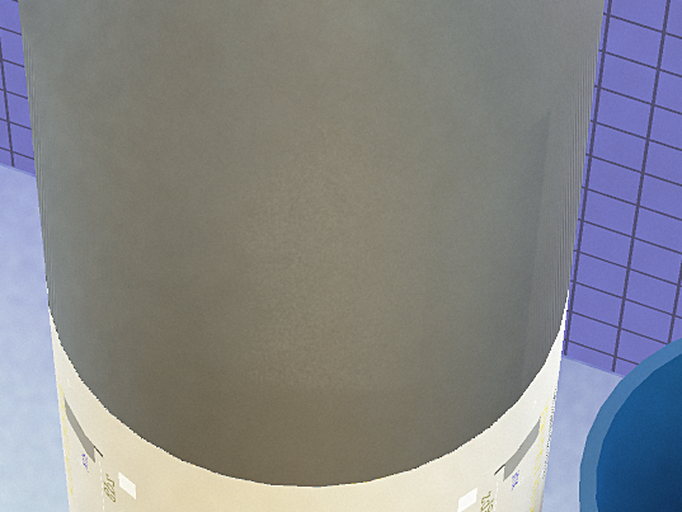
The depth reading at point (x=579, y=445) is 28.4 in.
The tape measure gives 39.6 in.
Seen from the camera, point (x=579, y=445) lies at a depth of 39.6 in.
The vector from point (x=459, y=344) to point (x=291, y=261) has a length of 2.3 in.
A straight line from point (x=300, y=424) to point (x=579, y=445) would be 11.8 in long.
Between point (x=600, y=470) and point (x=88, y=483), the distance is 5.2 in.
